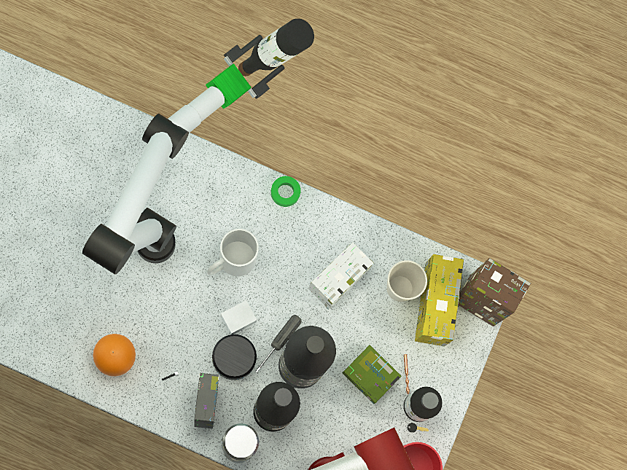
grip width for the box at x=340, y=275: 0.06 metres
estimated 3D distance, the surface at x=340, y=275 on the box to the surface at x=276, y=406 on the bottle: 0.35 metres
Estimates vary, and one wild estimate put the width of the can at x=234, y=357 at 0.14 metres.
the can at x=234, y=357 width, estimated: 0.08 metres
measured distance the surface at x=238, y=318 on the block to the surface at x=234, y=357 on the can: 0.08 metres
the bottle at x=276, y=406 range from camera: 2.25 metres
